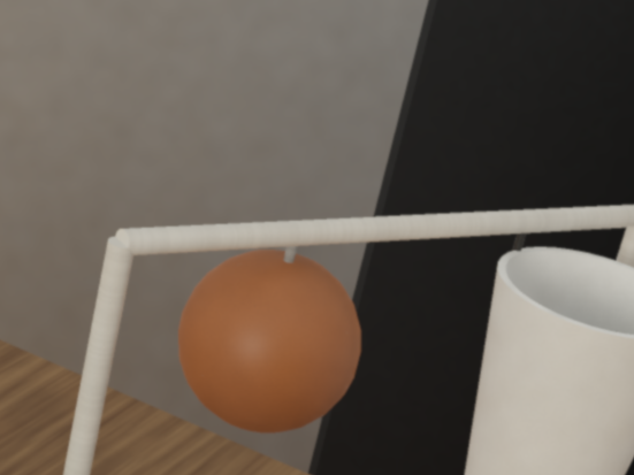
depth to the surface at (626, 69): 1.773 metres
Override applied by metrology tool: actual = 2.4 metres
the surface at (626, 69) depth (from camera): 2.4 metres
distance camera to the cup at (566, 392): 0.843 metres
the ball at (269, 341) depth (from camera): 0.788 metres
